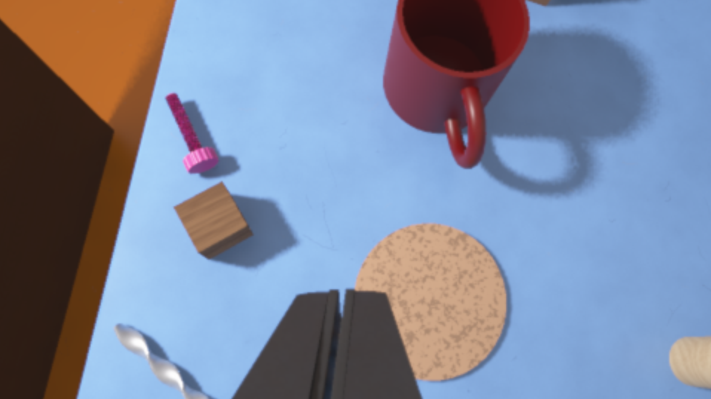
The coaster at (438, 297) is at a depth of 13.7 inches.
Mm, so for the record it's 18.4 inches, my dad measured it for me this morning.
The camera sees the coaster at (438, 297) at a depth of 18.4 inches.
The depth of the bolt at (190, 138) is 18.8 inches.
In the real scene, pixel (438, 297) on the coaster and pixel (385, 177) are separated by 4.3 inches, point to point.
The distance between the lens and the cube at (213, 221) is 17.3 inches.
